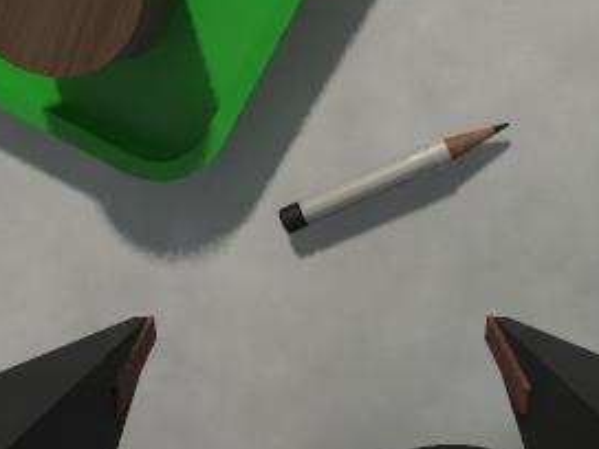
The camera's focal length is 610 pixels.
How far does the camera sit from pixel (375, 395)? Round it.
about 25 cm
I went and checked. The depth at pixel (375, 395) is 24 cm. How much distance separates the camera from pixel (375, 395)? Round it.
24 cm
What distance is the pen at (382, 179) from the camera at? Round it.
about 20 cm
